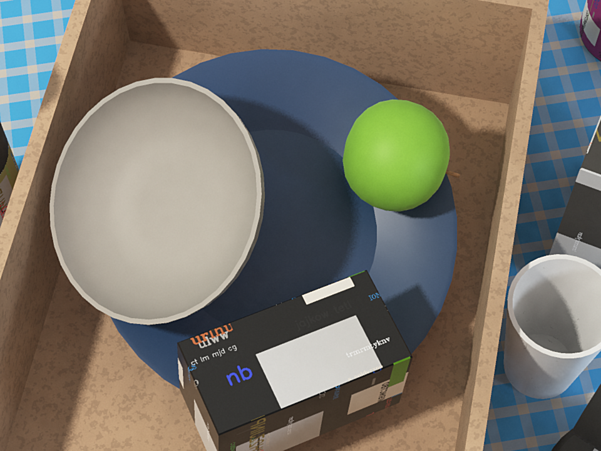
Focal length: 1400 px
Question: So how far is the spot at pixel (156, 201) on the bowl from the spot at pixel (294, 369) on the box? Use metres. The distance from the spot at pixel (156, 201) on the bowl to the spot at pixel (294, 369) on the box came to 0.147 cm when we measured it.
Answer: Roughly 0.147 metres. The 0.147 cm figure must have the wrong number or unit.

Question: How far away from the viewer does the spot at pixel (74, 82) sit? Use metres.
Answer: 0.901 metres

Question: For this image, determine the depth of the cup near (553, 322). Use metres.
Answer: 0.908 metres

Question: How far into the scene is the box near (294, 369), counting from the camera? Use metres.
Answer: 0.795 metres

